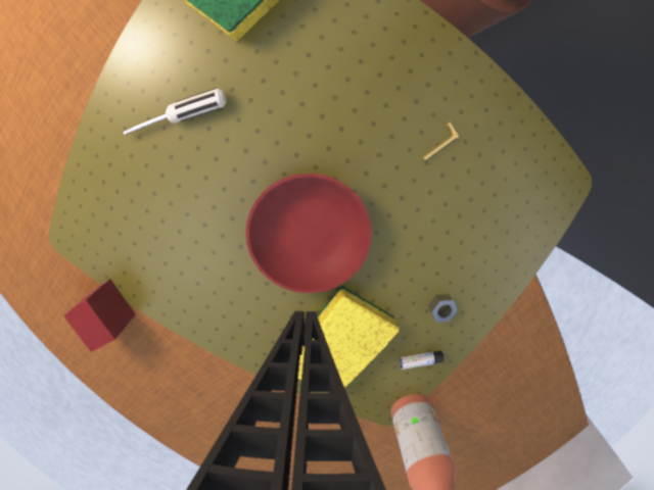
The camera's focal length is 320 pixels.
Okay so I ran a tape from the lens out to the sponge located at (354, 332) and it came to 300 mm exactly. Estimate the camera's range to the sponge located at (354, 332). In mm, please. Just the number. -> 300
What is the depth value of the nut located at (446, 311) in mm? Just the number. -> 322
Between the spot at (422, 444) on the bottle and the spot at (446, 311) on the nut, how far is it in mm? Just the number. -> 154
